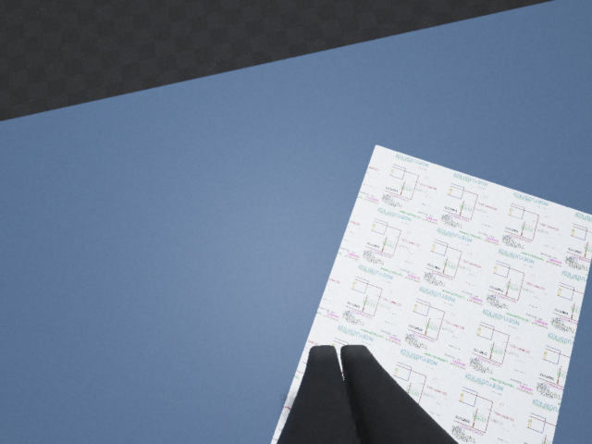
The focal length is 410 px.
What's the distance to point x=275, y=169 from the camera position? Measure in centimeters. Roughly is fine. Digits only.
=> 39
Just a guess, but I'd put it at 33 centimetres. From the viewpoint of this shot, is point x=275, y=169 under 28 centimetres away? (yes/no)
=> no
